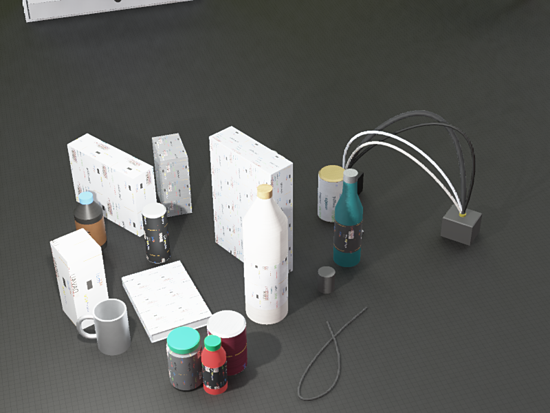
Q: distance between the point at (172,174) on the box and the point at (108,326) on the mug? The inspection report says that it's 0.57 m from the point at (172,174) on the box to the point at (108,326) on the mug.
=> 0.57 m
